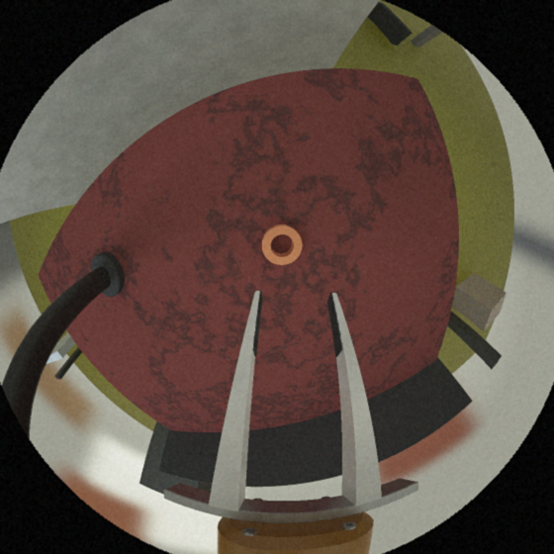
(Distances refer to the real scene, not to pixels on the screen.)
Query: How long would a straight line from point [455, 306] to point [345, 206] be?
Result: 258.6 centimeters
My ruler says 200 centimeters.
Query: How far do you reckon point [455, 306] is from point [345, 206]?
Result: 200 centimeters
